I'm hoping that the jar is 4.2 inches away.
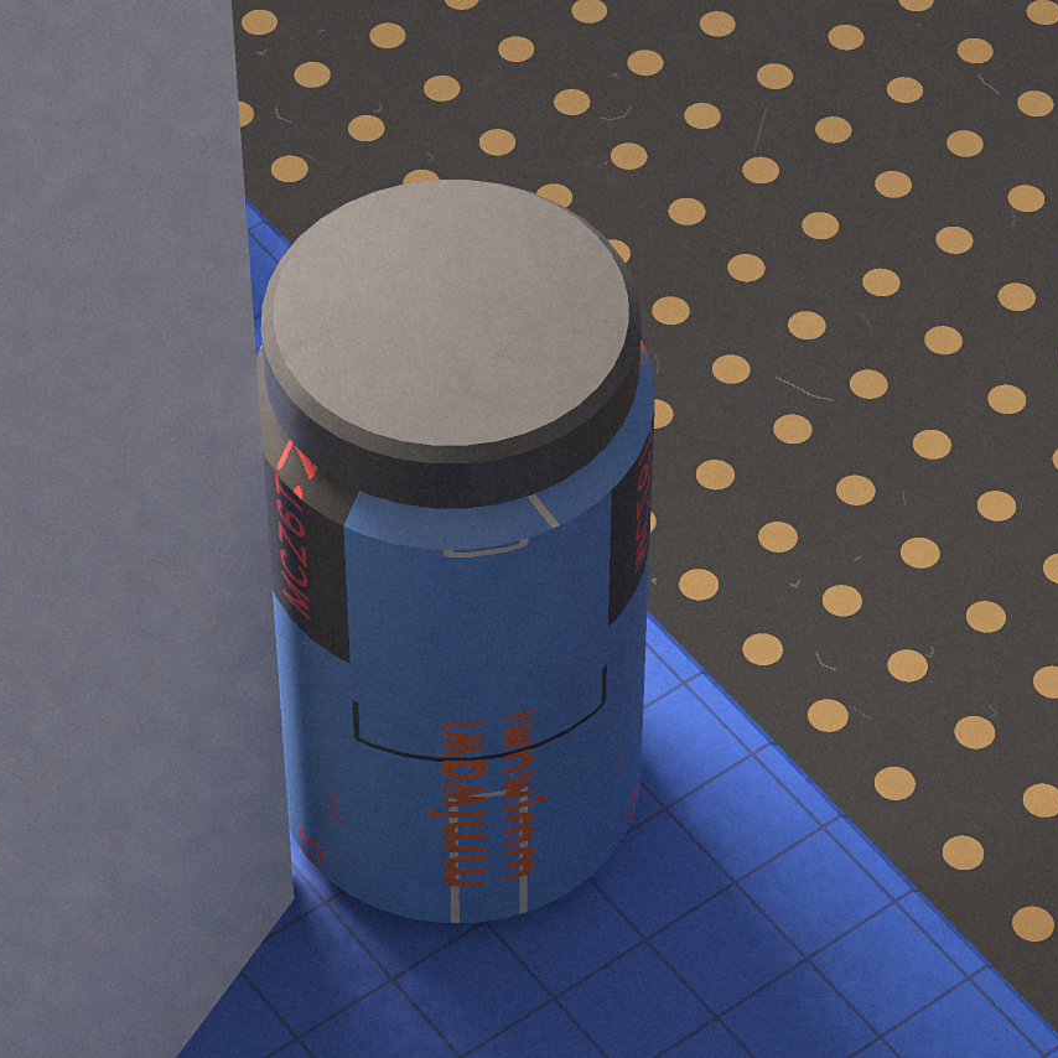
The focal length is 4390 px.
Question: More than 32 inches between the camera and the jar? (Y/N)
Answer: N

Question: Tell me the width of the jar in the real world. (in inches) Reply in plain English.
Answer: The width across the jar works out to 2.5 inches.

